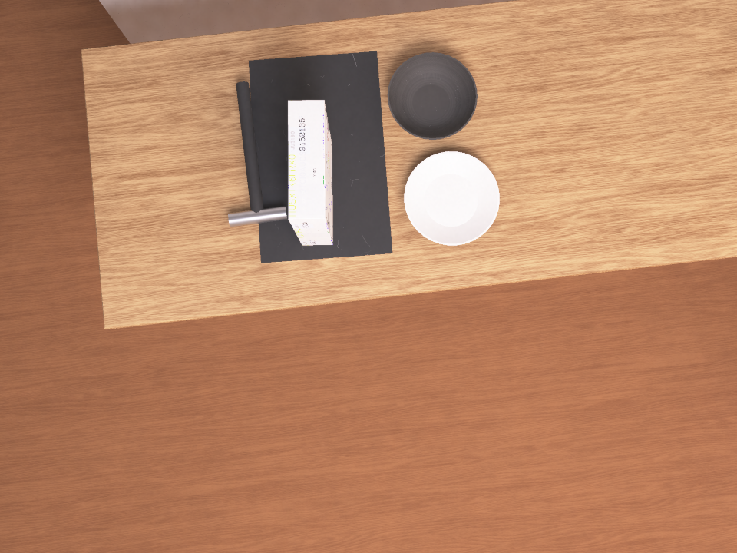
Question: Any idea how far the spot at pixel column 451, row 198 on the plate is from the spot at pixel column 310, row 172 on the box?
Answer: approx 0.38 meters

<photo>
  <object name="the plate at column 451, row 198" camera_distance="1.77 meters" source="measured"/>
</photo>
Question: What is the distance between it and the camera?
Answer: No need to estimate: it's 1.77 meters.

